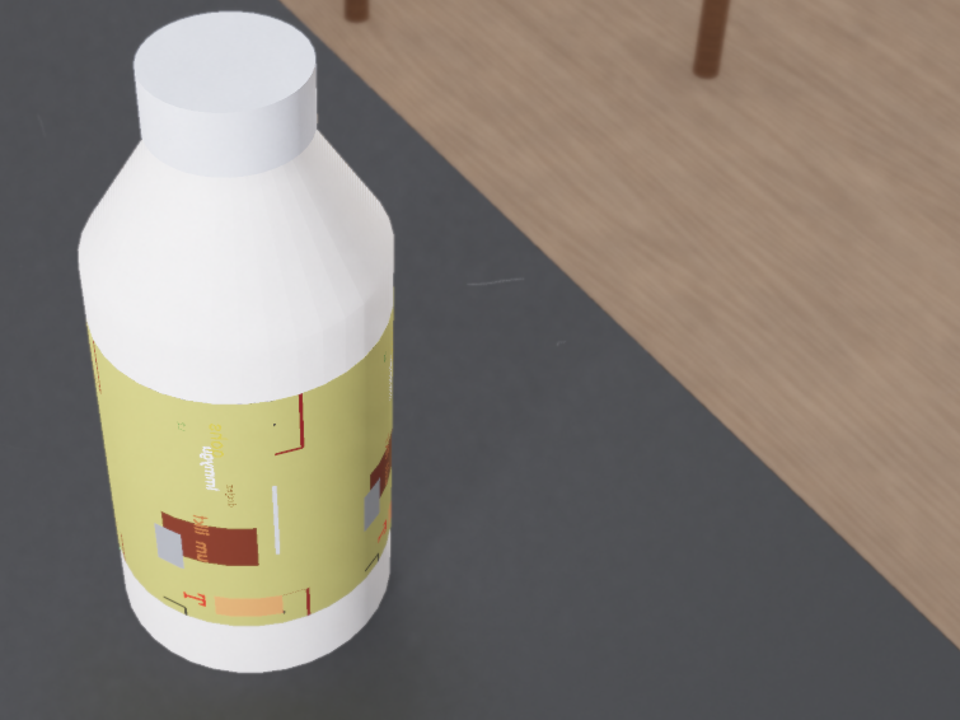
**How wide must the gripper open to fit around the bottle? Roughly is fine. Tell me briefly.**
2 inches

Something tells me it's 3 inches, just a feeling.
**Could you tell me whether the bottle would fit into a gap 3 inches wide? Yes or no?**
yes

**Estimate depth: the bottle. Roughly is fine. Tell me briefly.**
I'd estimate 11 inches.

